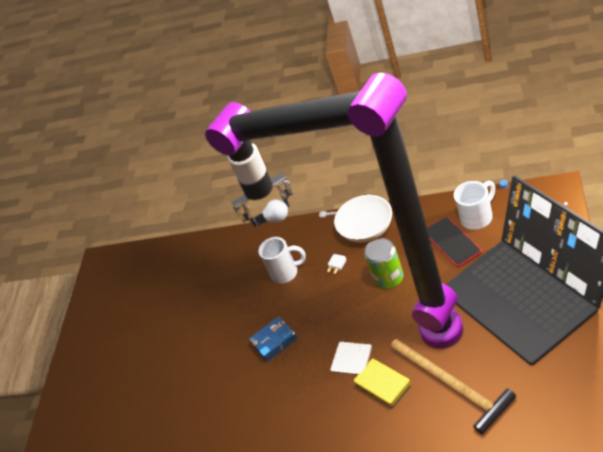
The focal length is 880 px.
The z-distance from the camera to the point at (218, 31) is 4.39 metres.
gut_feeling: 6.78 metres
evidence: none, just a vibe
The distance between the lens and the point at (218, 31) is 4.39 metres.
